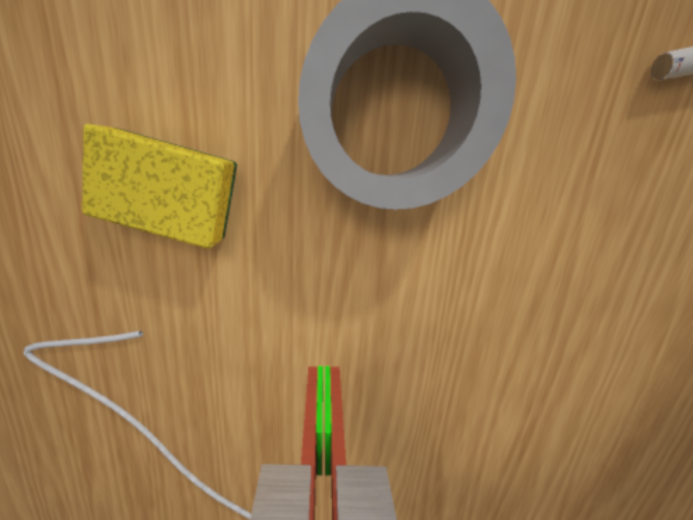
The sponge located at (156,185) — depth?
The depth at the sponge located at (156,185) is 19.9 centimetres.
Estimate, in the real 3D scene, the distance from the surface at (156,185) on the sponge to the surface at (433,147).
A string stretched from the surface at (156,185) on the sponge to the surface at (433,147) would measure 18.2 centimetres.
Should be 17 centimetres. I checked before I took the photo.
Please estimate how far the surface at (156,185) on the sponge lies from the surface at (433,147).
The 3D distance between the surface at (156,185) on the sponge and the surface at (433,147) comes to 17 centimetres.
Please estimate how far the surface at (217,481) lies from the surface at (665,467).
The Euclidean distance from the surface at (217,481) to the surface at (665,467) measures 39.1 centimetres.
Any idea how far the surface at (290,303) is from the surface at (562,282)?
In the real scene, the surface at (290,303) and the surface at (562,282) are separated by 19.2 centimetres, point to point.
